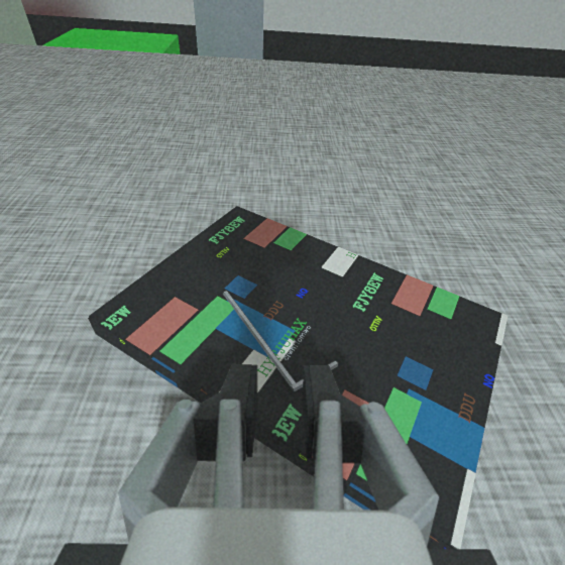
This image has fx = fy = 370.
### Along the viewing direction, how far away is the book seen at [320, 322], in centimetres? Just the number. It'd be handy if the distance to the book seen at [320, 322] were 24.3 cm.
22.1

